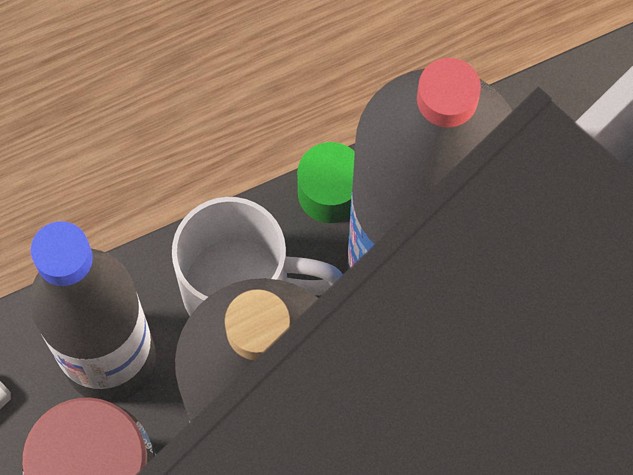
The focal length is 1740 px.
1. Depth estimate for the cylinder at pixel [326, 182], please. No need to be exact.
approx. 112 centimeters
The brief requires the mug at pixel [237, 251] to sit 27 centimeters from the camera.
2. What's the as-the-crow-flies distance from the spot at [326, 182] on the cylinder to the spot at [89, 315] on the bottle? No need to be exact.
approx. 22 centimeters
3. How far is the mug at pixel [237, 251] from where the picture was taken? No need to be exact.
approx. 114 centimeters
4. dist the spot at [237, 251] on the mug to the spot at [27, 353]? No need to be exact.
approx. 15 centimeters
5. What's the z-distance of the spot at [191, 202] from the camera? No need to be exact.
approx. 214 centimeters
